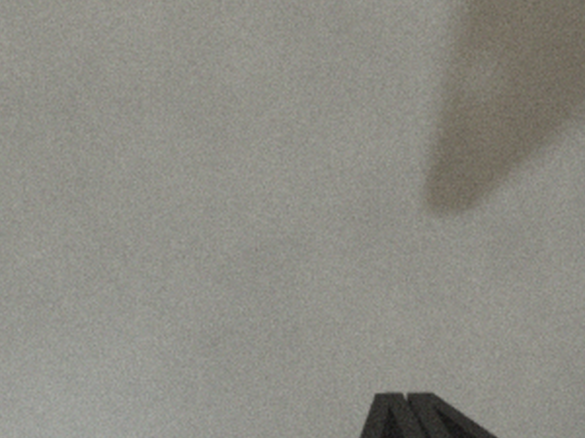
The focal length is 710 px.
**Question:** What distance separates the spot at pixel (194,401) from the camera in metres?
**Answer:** The spot at pixel (194,401) has a depth from the camera of 0.17 m.

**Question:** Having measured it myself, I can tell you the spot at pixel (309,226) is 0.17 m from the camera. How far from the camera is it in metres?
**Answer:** The camera is separated from the spot at pixel (309,226) by 0.17 m.

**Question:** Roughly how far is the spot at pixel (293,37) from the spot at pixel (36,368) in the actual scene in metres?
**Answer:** A straight line from the spot at pixel (293,37) to the spot at pixel (36,368) would be 0.099 m long.

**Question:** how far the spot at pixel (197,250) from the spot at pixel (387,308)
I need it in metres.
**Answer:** The distance from the spot at pixel (197,250) to the spot at pixel (387,308) is 0.047 m.

